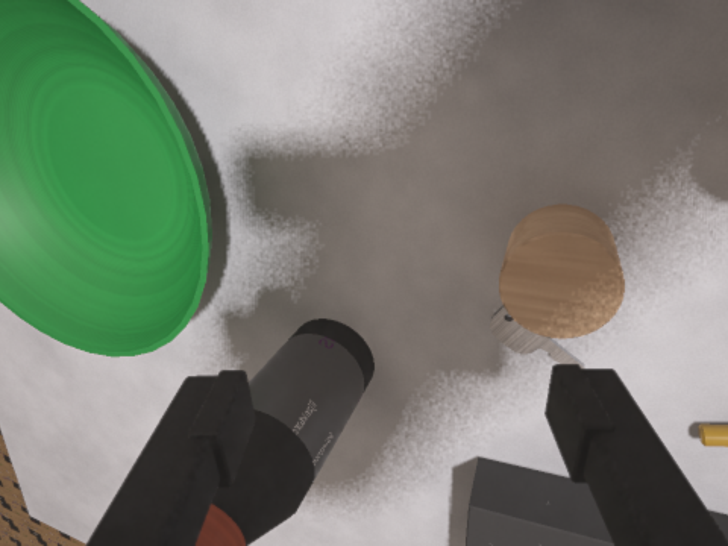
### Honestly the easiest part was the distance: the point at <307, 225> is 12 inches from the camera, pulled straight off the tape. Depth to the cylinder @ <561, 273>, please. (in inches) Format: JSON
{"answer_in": 8.4}

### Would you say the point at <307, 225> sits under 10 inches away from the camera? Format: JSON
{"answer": false}

